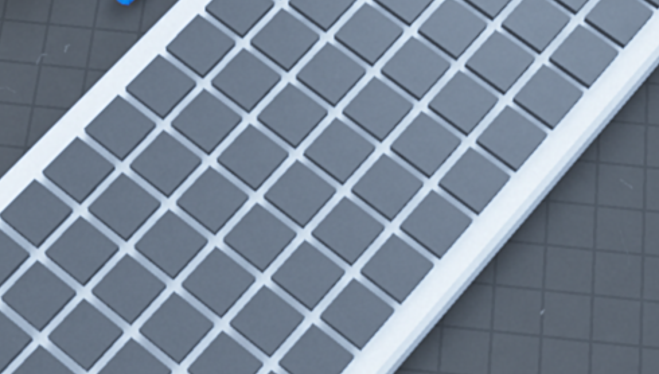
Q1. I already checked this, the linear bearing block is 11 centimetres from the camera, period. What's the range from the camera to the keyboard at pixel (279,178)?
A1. 56.2 centimetres

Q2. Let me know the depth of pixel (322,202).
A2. 55.9 centimetres

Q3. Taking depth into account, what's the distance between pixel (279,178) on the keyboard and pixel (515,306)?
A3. 8.3 centimetres

